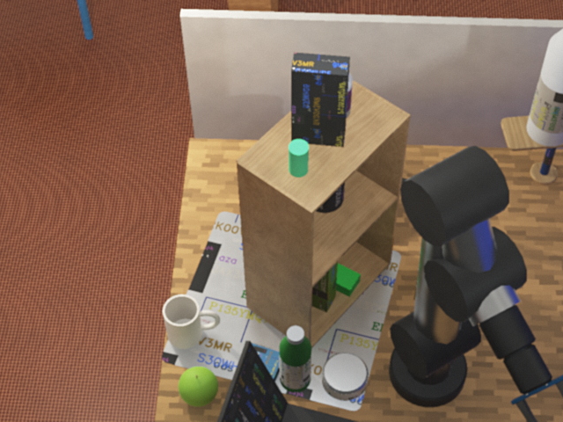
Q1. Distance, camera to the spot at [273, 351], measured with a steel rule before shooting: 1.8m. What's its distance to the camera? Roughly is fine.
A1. 1.8m.

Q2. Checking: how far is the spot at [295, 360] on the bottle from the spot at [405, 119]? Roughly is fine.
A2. 0.4m.

